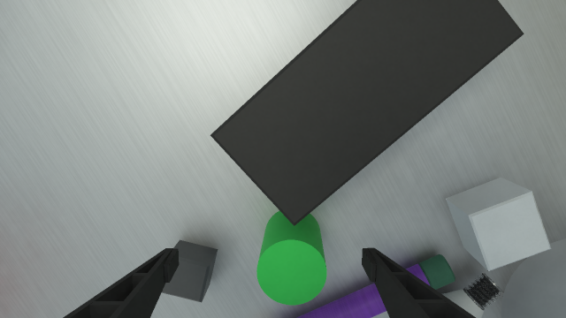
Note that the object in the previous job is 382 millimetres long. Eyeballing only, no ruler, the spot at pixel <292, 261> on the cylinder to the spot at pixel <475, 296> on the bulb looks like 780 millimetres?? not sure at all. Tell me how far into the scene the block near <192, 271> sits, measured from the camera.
199 millimetres
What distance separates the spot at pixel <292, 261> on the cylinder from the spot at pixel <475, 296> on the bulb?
102 millimetres
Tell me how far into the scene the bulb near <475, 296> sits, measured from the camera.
201 millimetres
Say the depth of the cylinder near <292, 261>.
170 millimetres
